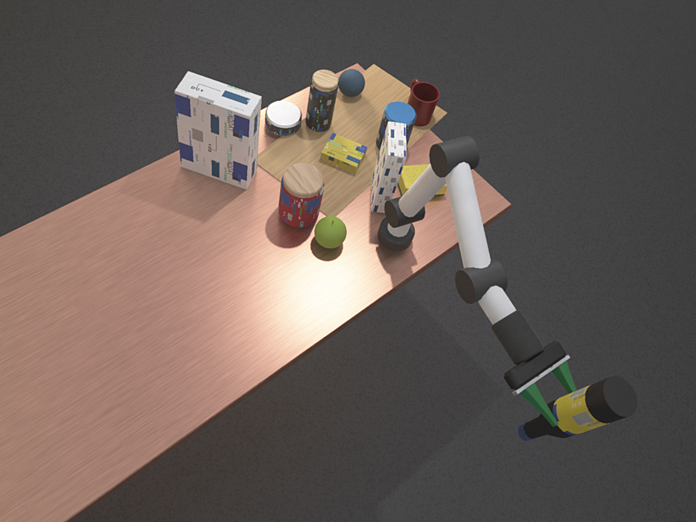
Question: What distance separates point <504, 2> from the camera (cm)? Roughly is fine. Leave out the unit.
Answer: 307

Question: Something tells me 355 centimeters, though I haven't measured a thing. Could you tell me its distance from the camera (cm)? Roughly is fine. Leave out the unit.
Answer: 307

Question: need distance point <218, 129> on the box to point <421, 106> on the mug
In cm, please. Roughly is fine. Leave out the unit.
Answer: 51

